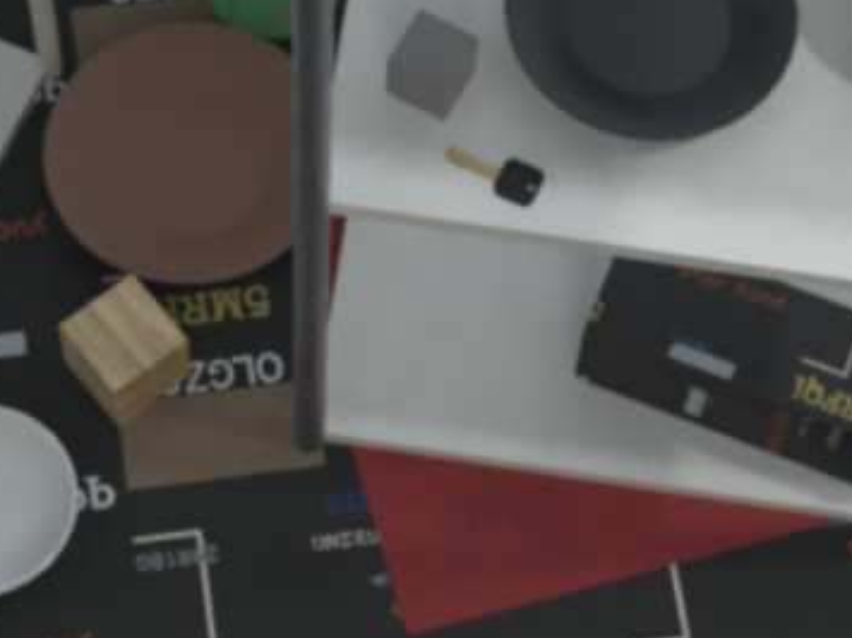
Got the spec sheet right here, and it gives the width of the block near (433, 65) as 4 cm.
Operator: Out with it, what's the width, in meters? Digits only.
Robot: 0.04
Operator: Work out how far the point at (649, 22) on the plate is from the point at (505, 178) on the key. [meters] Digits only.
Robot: 0.12
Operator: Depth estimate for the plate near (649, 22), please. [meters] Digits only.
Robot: 1.6
